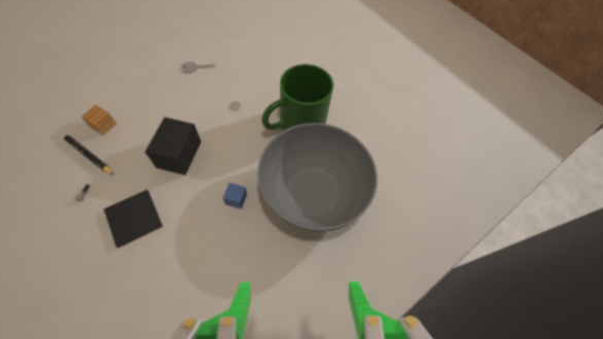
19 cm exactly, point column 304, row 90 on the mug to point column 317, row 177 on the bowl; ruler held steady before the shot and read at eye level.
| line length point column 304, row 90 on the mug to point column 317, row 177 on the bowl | 19 cm |
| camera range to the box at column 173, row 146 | 56 cm |
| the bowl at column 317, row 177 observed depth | 61 cm |
